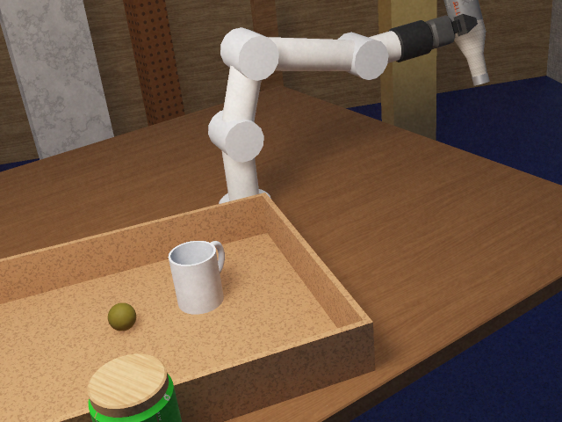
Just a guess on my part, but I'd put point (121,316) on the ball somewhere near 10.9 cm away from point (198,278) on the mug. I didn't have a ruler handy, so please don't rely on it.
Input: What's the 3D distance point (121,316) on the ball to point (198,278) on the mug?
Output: ~11.8 cm
